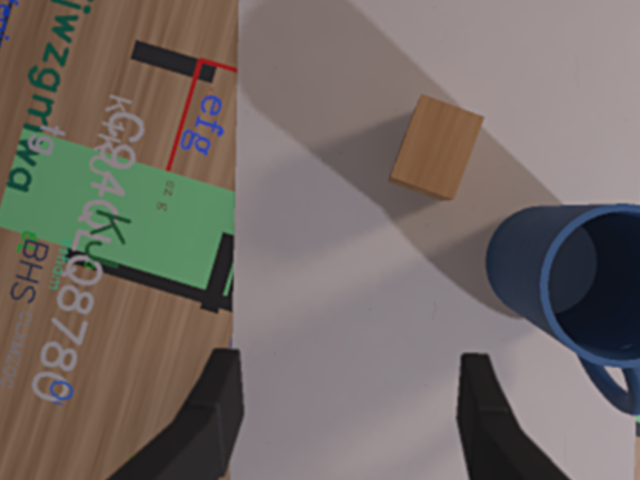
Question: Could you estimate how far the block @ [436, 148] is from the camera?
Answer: 28.3 cm

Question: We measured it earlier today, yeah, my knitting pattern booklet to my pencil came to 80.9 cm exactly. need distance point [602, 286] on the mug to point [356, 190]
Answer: 14.7 cm

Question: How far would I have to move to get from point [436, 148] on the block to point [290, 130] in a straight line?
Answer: 9.5 cm

